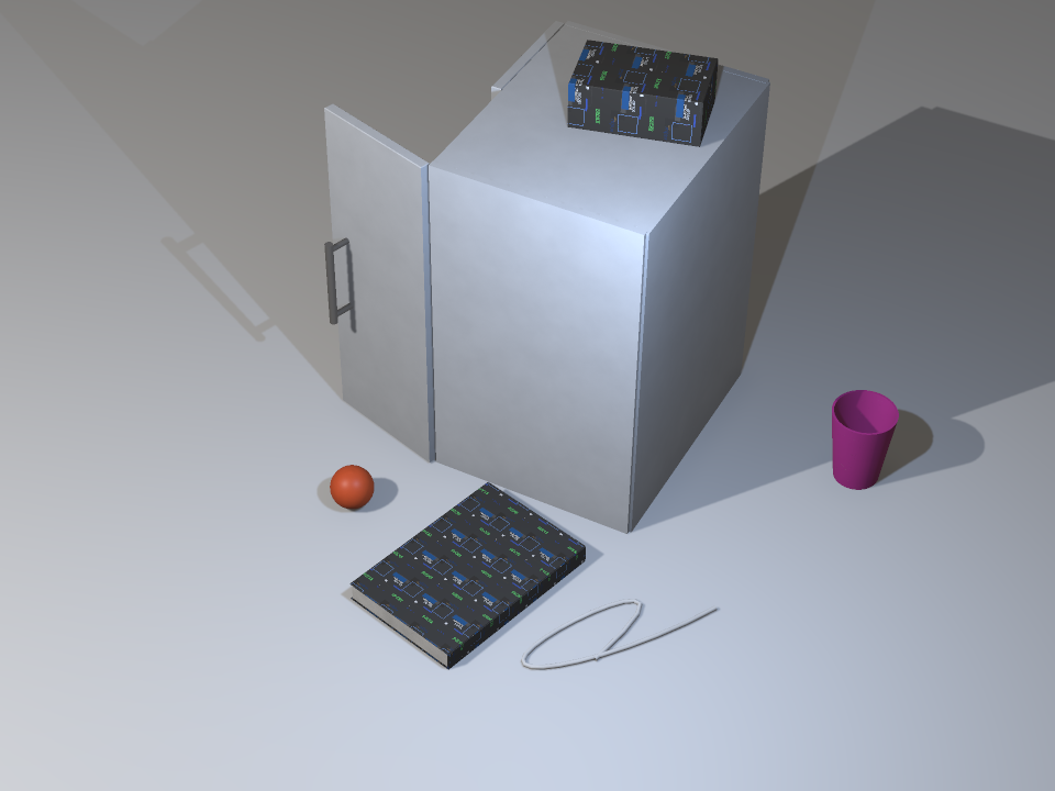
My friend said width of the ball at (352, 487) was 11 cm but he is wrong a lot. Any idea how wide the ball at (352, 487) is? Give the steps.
Depth ≈ 273.1 cm
Edges: (336, 502), (367, 471)
Size in pixels = √((367 - 336)² + (502 - 471)²) = 44 px
Focal length ≈ 2150 px
Actual size = depth × size in pixels / focal length = 273.1 × 44 / 2150 = 5.6 cm
